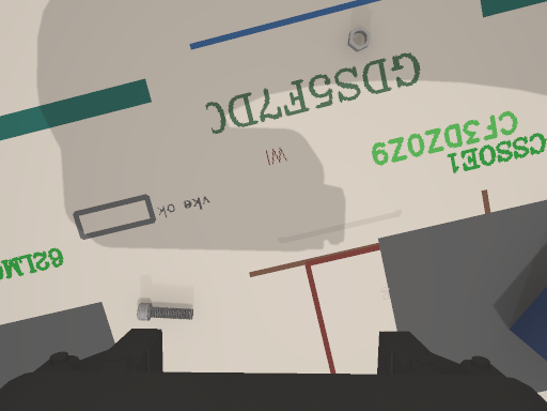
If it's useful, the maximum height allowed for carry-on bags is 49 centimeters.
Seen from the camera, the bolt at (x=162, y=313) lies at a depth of 22 centimeters.
